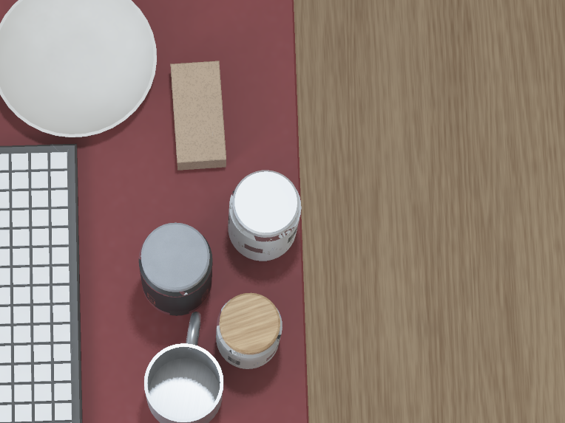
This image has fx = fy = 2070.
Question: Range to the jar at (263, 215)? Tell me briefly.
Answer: Looks like 1.9m.

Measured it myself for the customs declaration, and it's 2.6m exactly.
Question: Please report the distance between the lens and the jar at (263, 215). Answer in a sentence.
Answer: The depth is 2.6m.

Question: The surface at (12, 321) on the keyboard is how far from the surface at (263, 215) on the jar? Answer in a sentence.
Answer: I get 0.4m.

